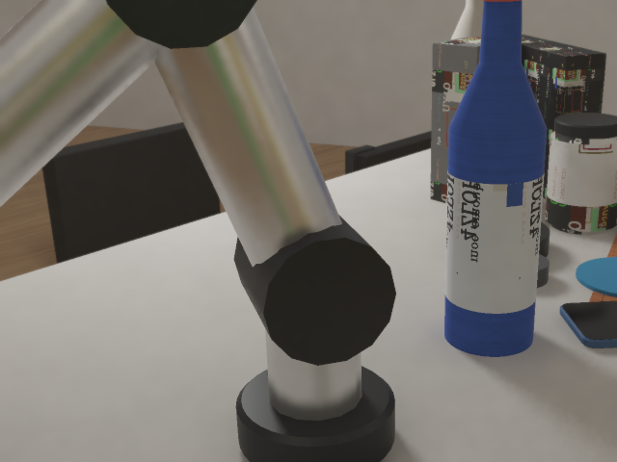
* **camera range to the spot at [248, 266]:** 21 in.
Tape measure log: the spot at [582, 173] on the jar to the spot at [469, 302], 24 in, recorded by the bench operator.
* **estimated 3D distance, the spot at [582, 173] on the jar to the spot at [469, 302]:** 24 in.
